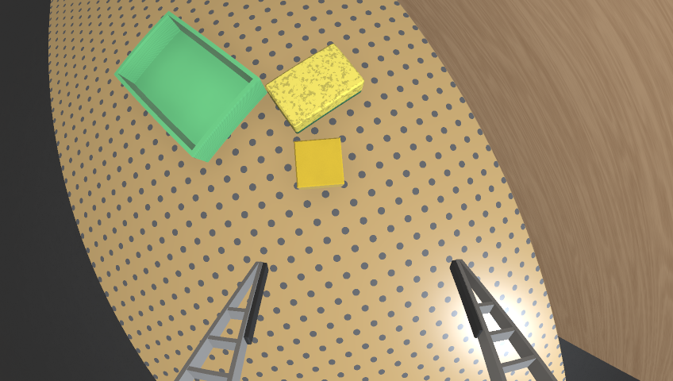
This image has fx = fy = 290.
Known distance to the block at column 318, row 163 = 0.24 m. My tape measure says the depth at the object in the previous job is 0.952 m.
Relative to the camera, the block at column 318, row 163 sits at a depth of 0.24 m.
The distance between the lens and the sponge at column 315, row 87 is 0.254 m.
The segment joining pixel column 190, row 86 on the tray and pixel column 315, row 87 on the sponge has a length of 0.143 m.
